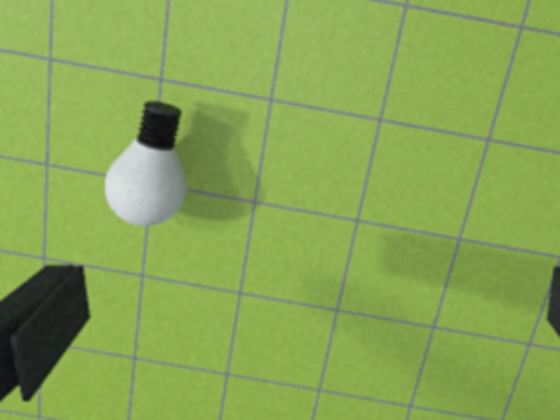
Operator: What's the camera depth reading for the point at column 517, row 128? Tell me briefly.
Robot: Depth: 0.18 meters.
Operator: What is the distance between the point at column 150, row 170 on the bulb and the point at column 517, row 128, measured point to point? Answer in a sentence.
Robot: That's roughly 0.116 meters.
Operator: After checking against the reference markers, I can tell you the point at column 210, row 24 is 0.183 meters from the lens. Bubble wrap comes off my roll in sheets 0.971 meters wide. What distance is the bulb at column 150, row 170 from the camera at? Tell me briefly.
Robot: Depth: 0.179 meters.
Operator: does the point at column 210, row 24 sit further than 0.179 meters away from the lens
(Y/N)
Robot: Y.
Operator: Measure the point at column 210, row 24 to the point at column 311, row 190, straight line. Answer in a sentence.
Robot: I get 0.065 meters.
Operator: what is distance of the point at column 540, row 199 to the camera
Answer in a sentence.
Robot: It's 0.195 meters away.
